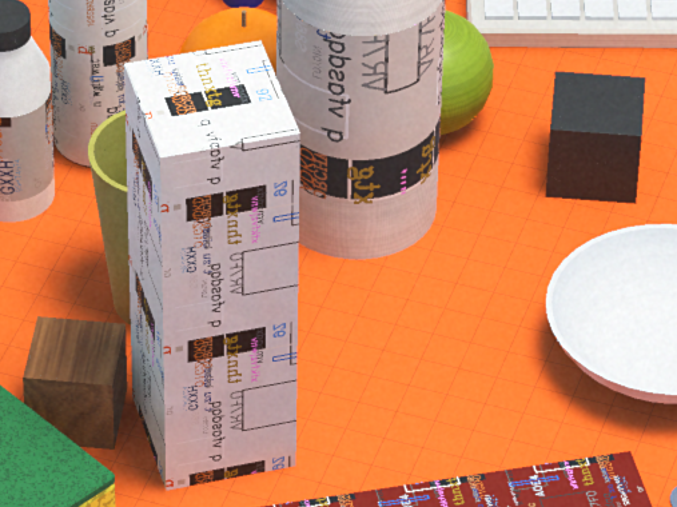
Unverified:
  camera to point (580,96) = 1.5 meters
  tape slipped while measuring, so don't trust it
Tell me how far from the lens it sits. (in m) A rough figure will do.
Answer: Roughly 2.3 meters.
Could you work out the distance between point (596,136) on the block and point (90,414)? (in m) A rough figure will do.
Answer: It comes to 0.3 meters.
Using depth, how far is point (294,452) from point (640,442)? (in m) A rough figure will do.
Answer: 0.2 meters or so.
